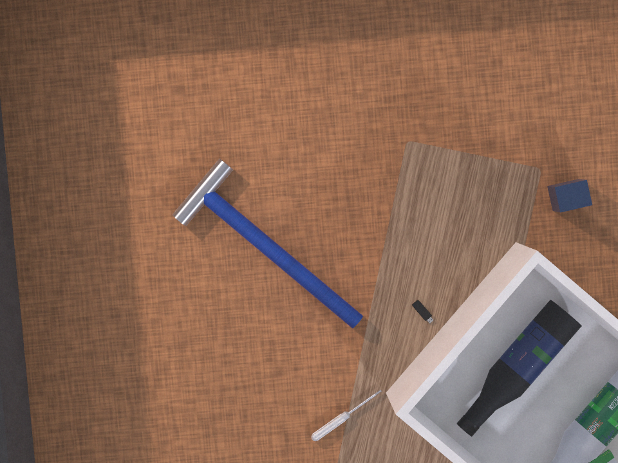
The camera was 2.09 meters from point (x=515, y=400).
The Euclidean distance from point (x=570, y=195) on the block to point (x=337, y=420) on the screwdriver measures 0.48 meters.
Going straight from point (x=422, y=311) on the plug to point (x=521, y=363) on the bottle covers 0.17 meters.
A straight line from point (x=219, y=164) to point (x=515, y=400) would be 0.57 meters long.
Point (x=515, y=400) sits 2.09 meters from the camera.
